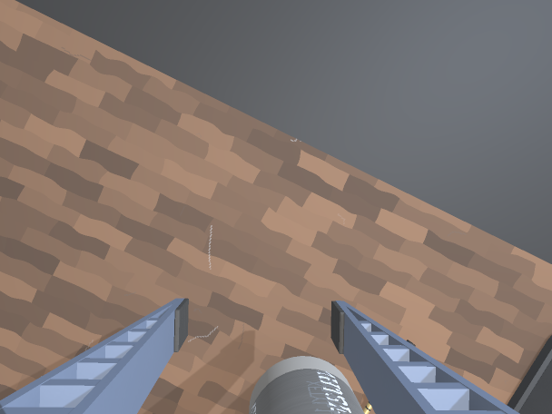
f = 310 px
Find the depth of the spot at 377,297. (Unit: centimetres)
roughly 20.1 centimeters
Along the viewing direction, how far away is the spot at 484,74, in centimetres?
roughly 20.4 centimeters
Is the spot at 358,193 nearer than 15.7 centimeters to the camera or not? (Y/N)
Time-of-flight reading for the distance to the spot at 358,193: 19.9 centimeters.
N
